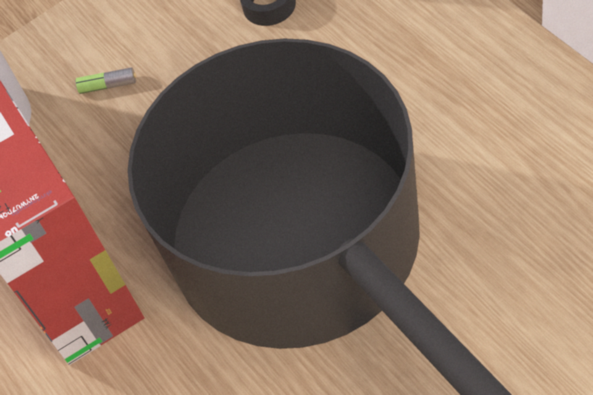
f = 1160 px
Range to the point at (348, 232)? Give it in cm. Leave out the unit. 88
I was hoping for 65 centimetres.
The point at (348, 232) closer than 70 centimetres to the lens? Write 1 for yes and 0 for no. 0
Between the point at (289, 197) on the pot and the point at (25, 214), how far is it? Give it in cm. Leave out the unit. 24
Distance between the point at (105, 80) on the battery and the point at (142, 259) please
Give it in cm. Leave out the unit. 18
